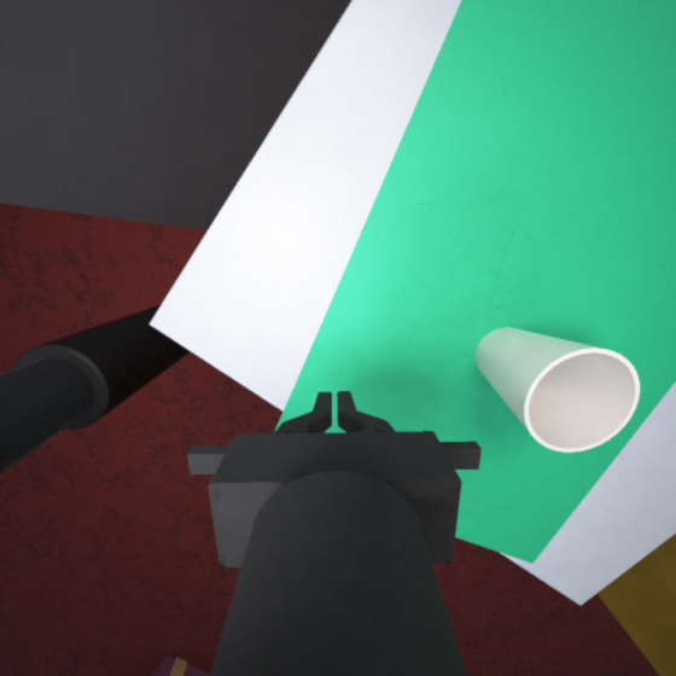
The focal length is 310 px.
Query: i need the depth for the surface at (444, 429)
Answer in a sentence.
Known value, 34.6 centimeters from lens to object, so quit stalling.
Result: The camera is 34.6 centimeters from the surface at (444, 429).
